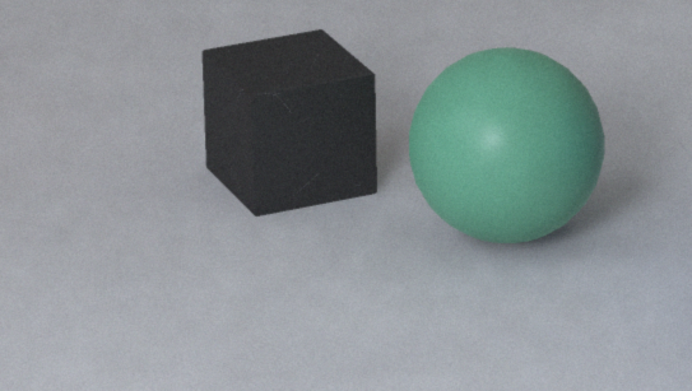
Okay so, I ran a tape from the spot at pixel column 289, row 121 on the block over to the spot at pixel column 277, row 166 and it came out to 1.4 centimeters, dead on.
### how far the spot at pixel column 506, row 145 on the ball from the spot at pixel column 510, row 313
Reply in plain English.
4.7 centimeters

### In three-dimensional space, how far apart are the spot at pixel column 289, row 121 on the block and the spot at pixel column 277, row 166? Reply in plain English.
1.4 centimeters

